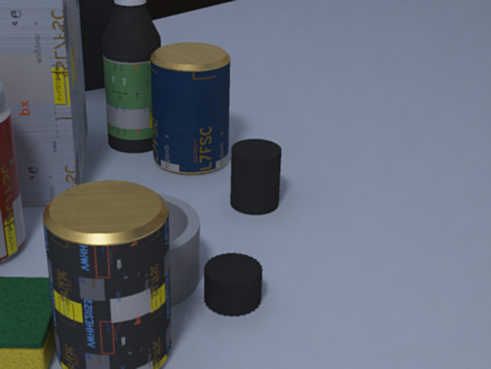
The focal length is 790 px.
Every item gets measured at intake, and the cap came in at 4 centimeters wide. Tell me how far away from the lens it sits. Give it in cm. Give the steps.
True span = 4.0 cm (given)
Edges: (204, 284), (261, 284)
Apparent span = 261 - 204 = 57 px
Depth = focal length * true span / apparent span = 790 * 4.0 / 57 = 55.4 cm
